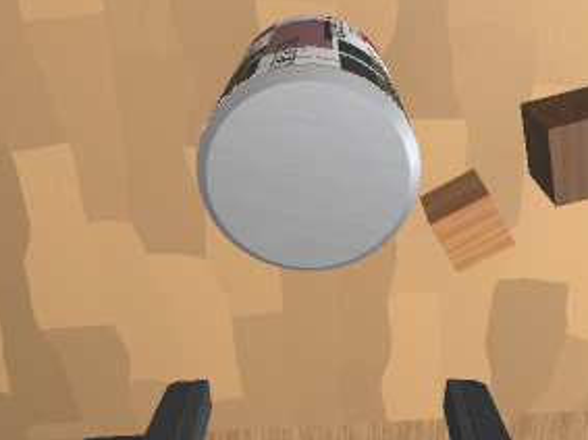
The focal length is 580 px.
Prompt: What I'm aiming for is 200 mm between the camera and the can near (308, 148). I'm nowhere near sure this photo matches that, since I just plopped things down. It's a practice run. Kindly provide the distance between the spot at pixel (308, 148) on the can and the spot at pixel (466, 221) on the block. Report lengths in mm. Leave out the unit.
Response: 127

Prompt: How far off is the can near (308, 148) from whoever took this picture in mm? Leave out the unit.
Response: 182

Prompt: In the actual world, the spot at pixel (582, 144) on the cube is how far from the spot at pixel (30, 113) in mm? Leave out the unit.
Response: 264

